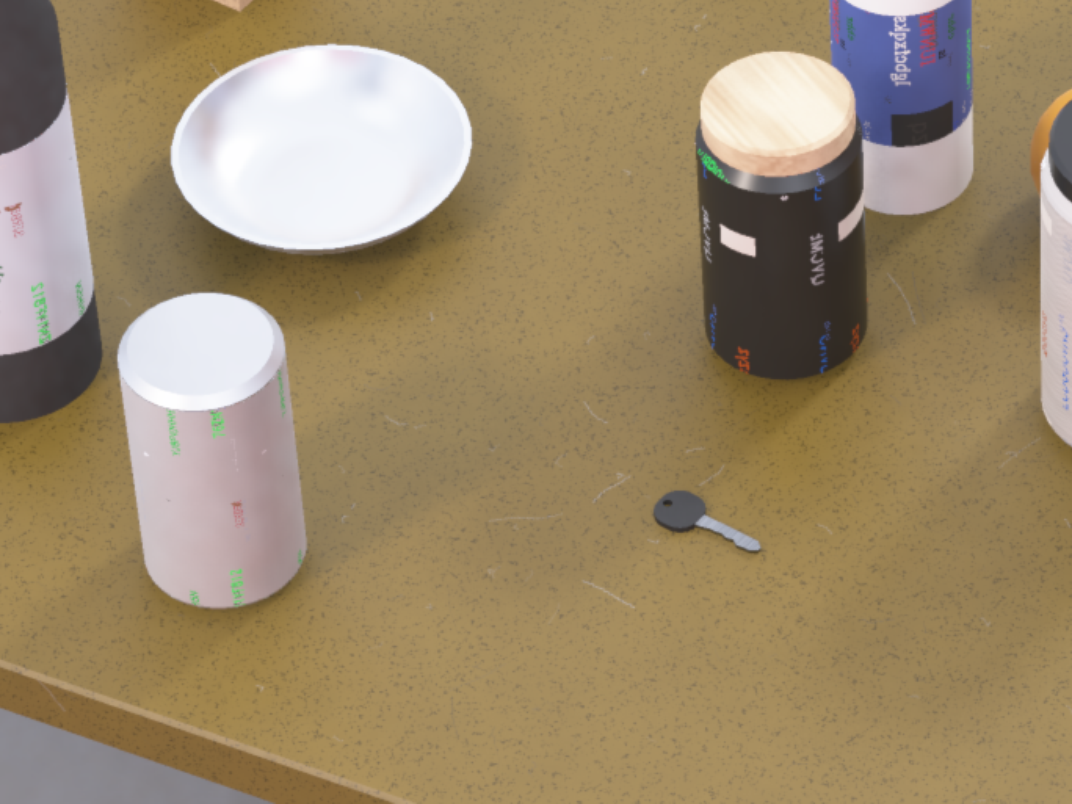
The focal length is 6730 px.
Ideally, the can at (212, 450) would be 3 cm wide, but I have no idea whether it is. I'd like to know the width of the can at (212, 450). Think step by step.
Distance from the camera ≈ 268.0 cm
Edge pixels: (132, 459), (294, 441)
Size in pixels = √((294 - 132)² + (459 - 441)²) = 163 px
Physical size = distance from the camera · size in pixels / focal length = 268.0 · 163 / 6730 = 6.5 cm
